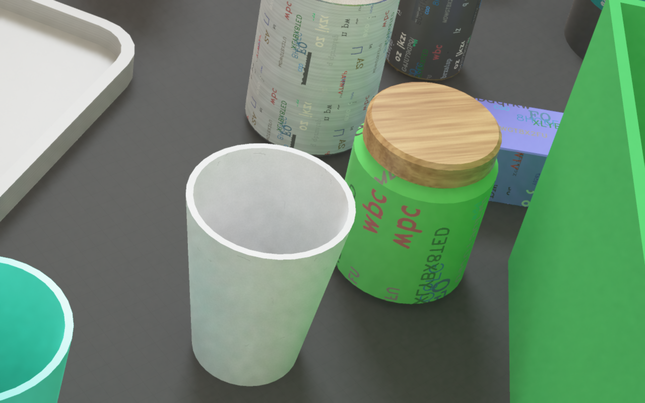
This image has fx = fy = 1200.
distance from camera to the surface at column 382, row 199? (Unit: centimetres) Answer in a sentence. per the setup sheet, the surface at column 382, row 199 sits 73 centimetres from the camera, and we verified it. Measured from the camera, the surface at column 382, row 199 is 73 cm away.
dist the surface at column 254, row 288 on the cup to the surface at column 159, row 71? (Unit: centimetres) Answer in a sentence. The straight-line distance between the surface at column 254, row 288 on the cup and the surface at column 159, row 71 is 33.5 cm.
